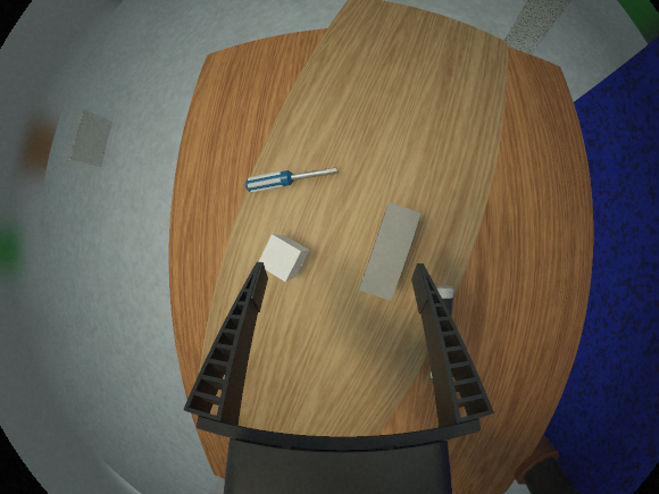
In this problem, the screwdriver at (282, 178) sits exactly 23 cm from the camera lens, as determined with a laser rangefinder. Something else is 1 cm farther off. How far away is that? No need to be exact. 24 cm.
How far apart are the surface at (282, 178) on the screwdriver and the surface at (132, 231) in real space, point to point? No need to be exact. 150 cm.
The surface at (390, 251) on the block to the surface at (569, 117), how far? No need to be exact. 34 cm.
